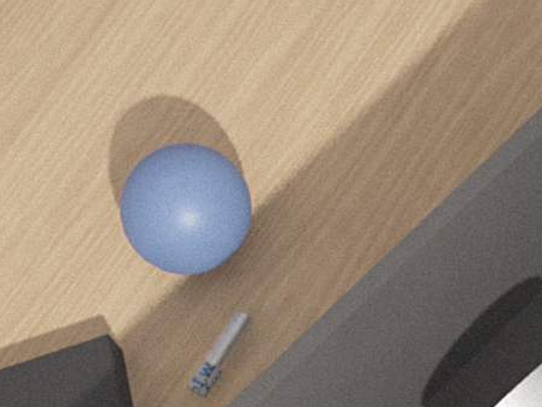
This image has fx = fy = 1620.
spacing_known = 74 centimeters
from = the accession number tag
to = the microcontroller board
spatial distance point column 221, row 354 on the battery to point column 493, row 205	17 centimeters.
